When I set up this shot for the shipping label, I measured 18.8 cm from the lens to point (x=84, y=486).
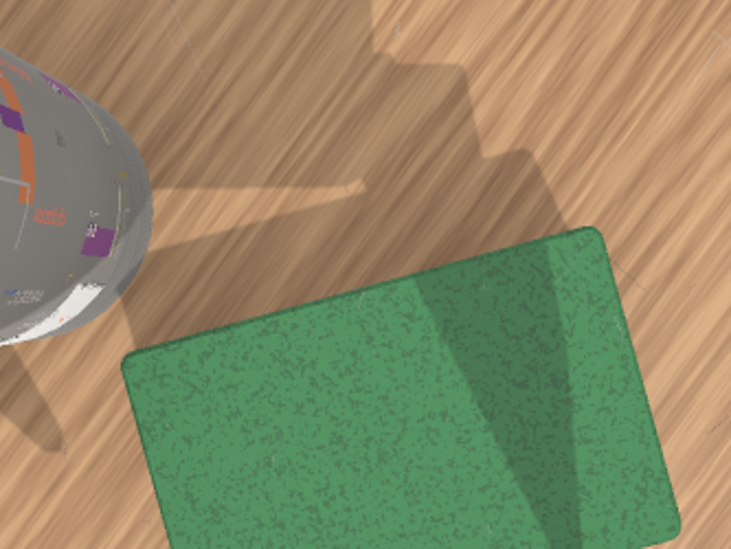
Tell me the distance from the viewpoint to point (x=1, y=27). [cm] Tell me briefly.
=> 19 cm from the camera.
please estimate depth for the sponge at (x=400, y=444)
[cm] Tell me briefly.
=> 15.5 cm from the camera.
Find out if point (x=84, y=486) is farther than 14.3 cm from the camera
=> Yes.
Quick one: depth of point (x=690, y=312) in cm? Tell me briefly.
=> Depth: 18 cm.
